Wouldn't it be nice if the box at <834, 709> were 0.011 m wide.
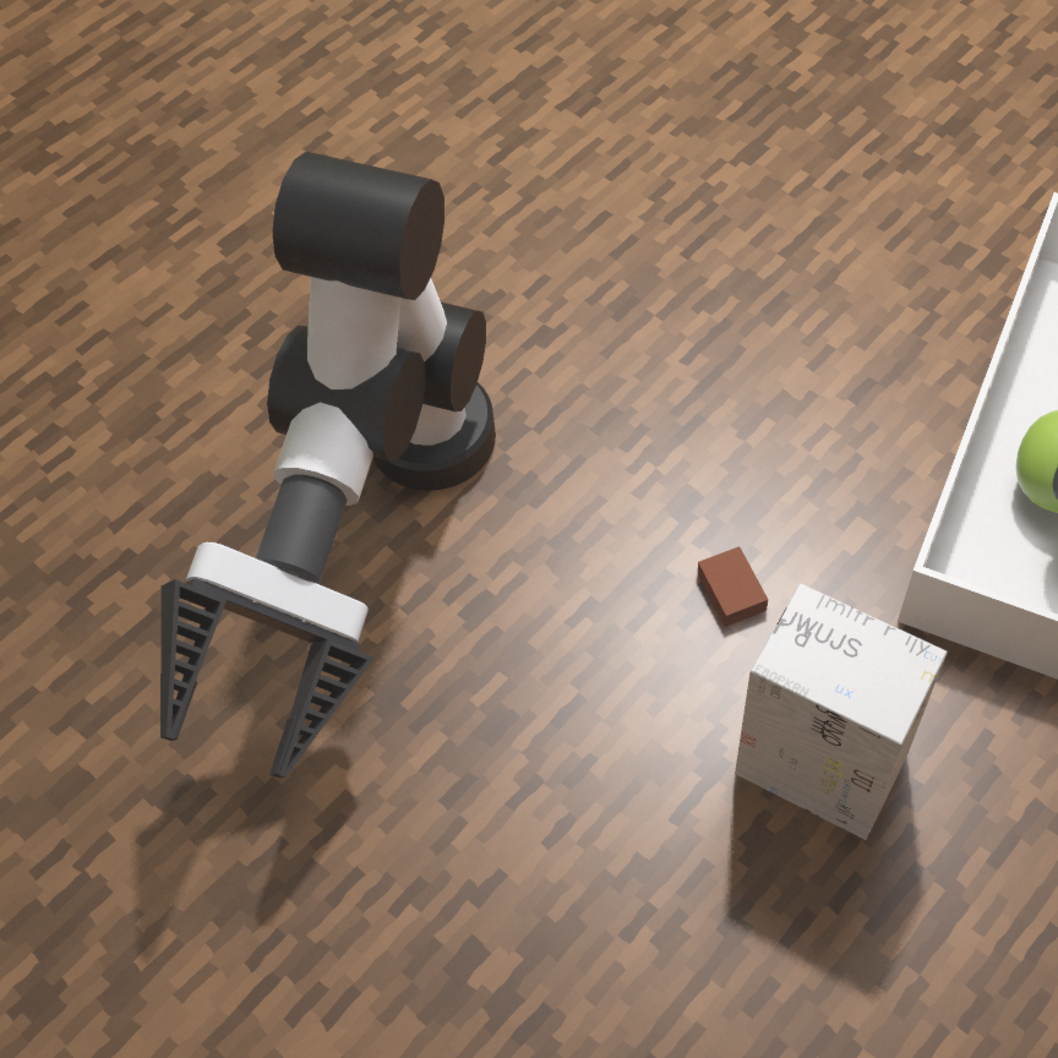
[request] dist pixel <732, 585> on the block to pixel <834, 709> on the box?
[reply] I'd say 0.222 m.
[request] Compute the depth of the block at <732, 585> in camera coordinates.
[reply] 1.109 m, roughly.
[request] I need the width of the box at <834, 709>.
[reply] Approximately 0.102 m.
